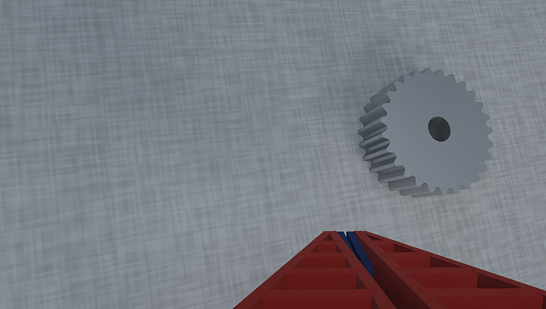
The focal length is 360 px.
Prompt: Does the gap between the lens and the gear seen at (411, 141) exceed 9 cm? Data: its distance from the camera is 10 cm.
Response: yes

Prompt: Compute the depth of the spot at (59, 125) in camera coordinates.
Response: approx. 9.1 cm

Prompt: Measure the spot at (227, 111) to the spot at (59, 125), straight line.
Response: approx. 4.3 cm

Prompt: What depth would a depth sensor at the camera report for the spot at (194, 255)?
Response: approx. 9.3 cm

